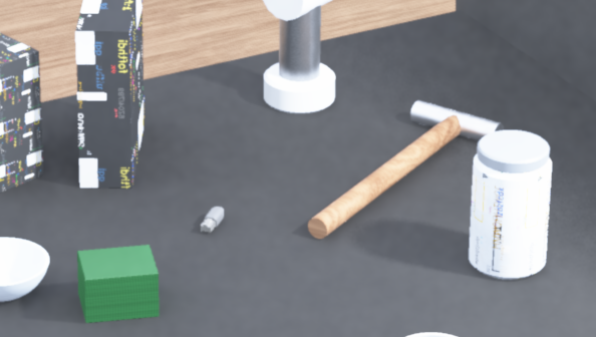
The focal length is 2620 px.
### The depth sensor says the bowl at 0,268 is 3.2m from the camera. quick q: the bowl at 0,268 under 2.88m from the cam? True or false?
false

